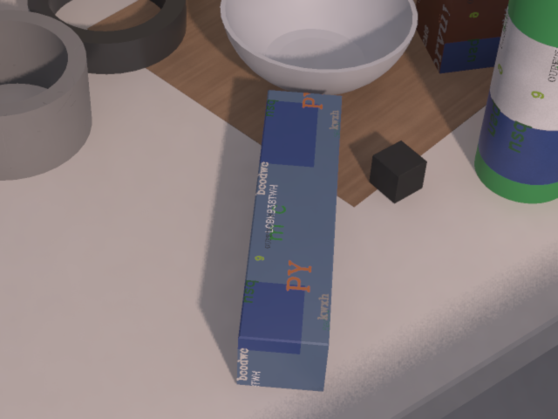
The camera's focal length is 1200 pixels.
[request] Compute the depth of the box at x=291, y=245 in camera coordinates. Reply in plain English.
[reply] 603 millimetres or so.
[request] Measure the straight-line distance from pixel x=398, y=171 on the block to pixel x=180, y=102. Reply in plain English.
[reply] I'd say 150 millimetres.
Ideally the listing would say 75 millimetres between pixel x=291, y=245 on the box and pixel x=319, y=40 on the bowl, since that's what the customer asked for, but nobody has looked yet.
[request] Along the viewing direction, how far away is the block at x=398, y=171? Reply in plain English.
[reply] Looks like 667 millimetres.
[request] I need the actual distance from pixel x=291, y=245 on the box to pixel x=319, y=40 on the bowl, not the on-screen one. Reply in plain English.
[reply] The distance is about 217 millimetres.
